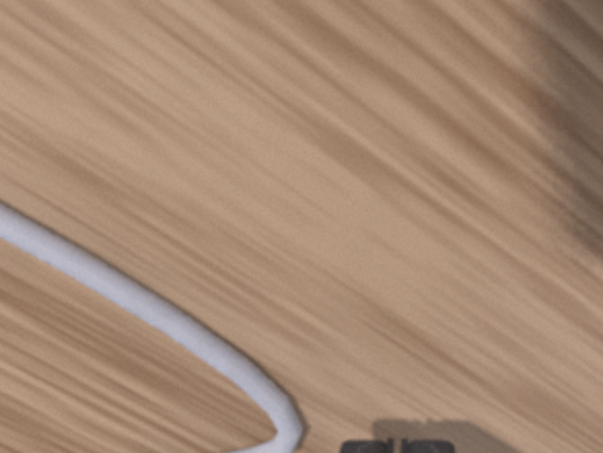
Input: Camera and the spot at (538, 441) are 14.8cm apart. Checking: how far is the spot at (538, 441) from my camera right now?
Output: 14.8cm
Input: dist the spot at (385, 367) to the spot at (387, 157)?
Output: Roughly 4cm
